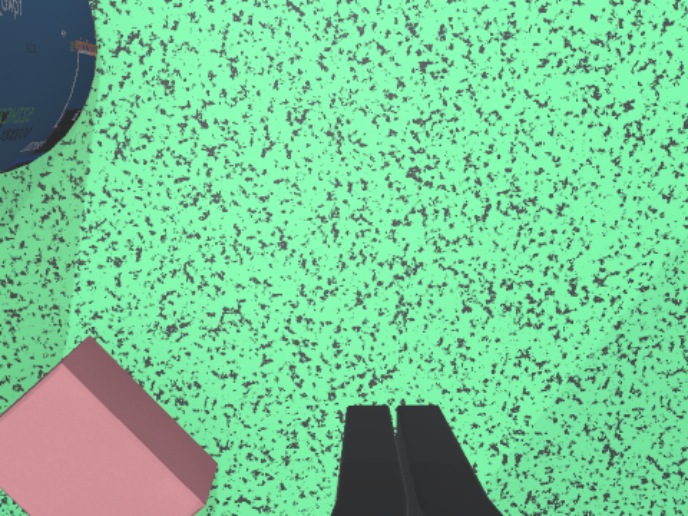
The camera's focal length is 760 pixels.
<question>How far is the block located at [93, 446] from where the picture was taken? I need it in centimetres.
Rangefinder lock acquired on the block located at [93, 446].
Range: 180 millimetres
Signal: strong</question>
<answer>18 centimeters</answer>
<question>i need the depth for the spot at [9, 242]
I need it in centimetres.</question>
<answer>19.3 centimeters</answer>
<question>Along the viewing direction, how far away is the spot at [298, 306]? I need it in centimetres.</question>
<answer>19.9 centimeters</answer>
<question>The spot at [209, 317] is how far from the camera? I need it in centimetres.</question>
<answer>19.9 centimeters</answer>
